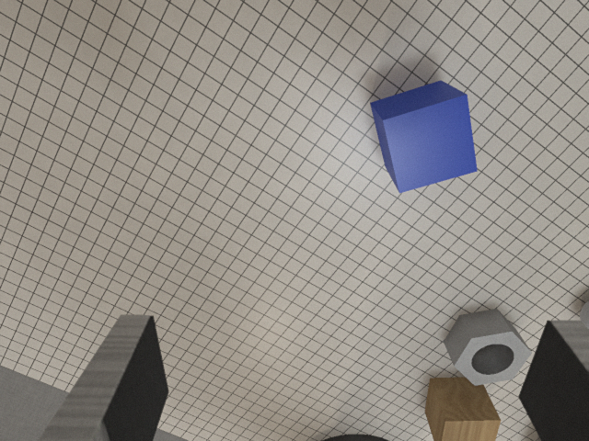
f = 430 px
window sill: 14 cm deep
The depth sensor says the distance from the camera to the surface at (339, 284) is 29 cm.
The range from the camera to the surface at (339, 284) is 29 cm.
